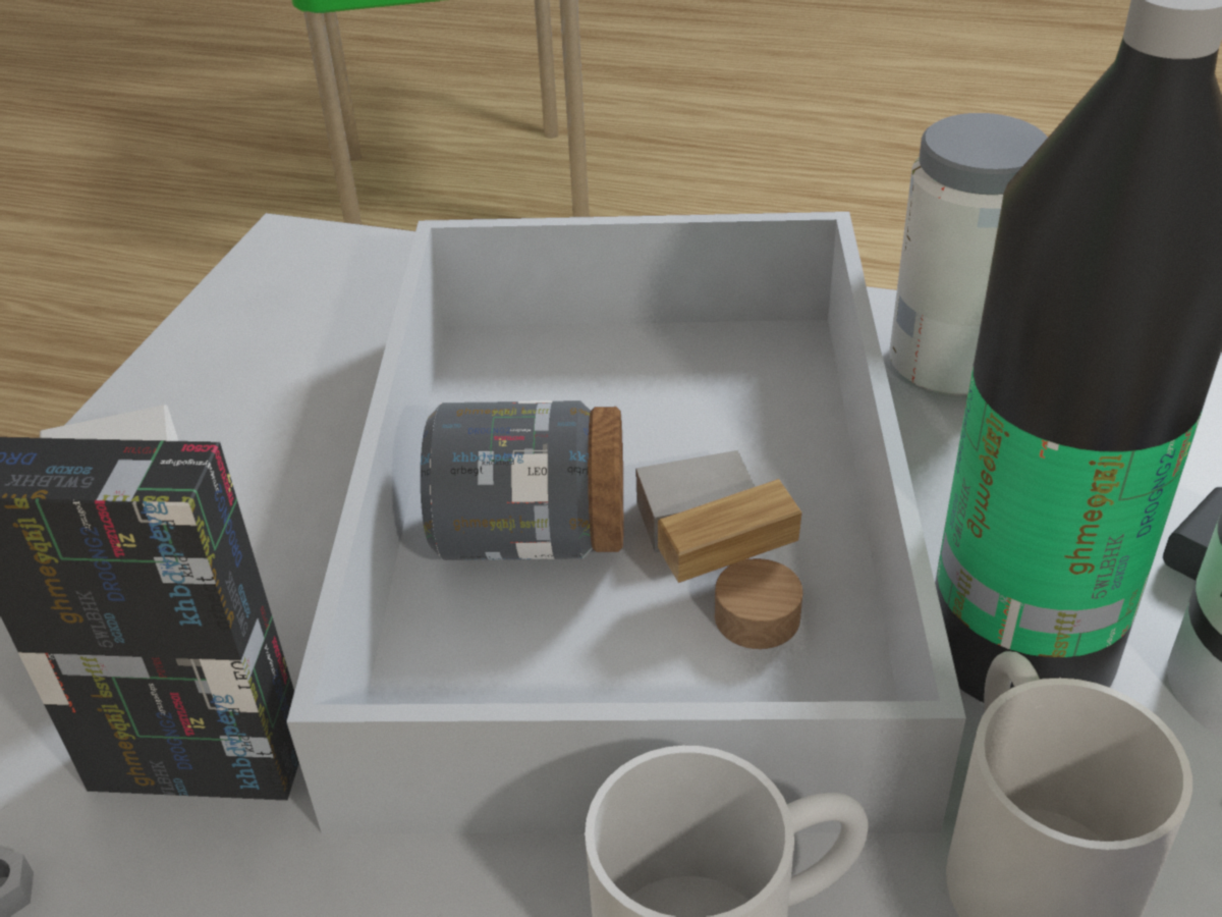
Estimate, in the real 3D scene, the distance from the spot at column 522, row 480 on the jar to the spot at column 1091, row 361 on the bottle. about 10.5 inches
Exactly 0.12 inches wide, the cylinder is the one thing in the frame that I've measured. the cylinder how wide Roughly 1.6 inches. The 0.12 inches figure must have the wrong number or unit.
